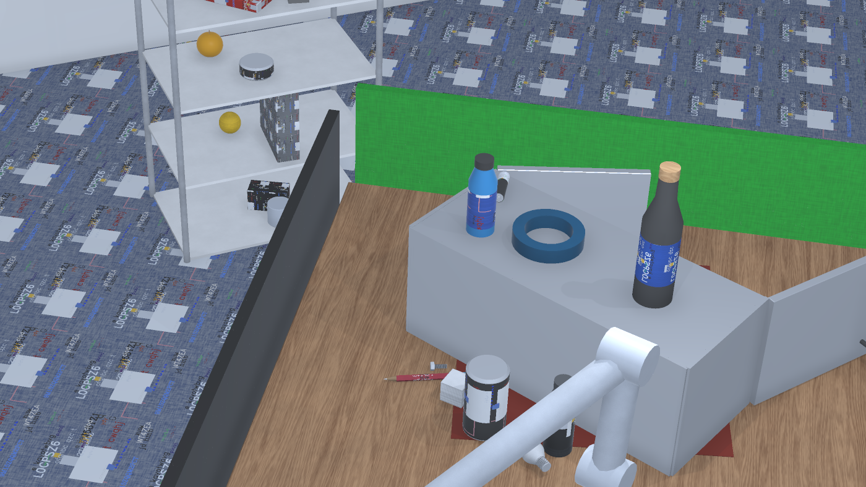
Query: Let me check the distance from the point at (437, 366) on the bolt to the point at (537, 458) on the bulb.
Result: 0.27 metres
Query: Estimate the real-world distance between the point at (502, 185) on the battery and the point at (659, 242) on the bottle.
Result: 0.37 metres
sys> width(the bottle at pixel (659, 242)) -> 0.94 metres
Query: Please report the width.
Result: About 0.06 metres, going by the photo. Is 0.94 metres a typo?
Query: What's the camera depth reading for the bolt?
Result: 2.66 metres
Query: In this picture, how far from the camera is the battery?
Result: 2.69 metres
